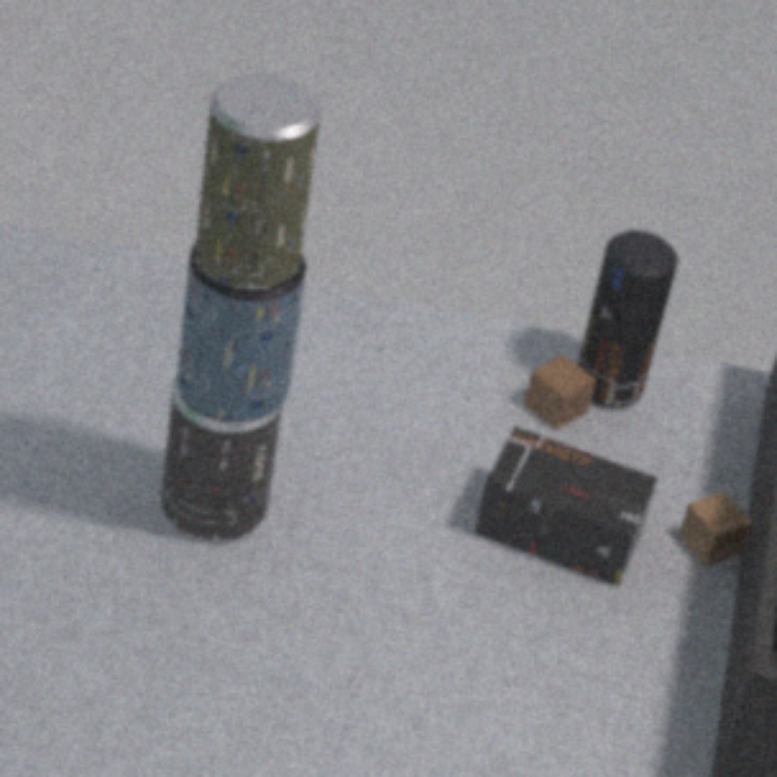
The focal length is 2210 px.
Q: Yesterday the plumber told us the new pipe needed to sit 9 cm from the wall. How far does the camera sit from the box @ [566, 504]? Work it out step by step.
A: True size ≈ 10.8 cm
Opposite edges: (488, 477), (639, 532)
Apparent size = √((639 − 488)² + (532 − 477)²) = 161 px
Depth = focal length × true size / apparent size = 2210 × 10.8 / 161 = 148.2 cm
